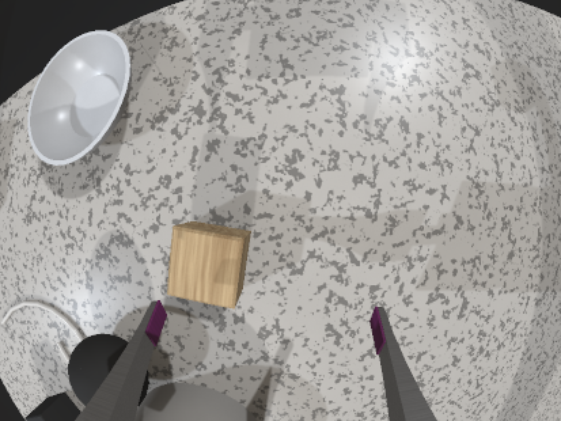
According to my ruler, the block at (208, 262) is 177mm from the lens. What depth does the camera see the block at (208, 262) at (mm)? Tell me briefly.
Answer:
177mm from the camera.
